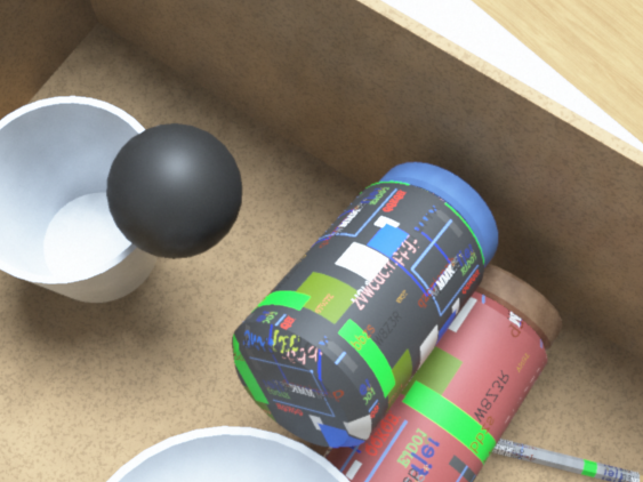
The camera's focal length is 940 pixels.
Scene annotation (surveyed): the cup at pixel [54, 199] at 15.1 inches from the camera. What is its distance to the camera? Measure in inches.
15.1

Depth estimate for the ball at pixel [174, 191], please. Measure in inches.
11.2

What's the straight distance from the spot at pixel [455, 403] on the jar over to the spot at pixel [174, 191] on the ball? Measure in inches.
4.6

